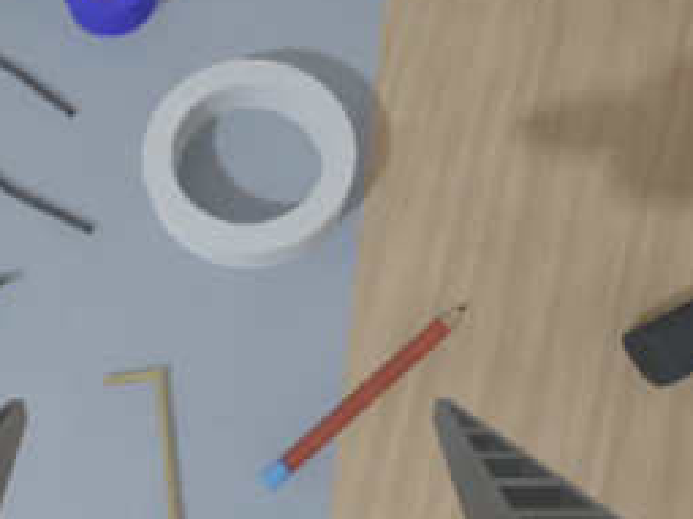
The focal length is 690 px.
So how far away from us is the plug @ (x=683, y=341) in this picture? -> 0.323 m
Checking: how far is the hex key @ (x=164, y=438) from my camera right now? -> 0.306 m
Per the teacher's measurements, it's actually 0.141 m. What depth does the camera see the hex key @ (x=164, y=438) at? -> 0.141 m
